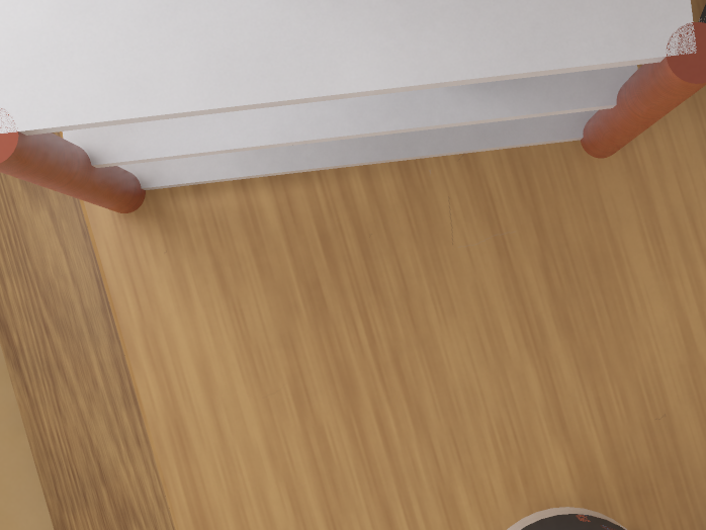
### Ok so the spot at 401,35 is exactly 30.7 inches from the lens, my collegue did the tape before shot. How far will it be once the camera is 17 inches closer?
13.7 inches

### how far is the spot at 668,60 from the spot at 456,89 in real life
7.6 inches

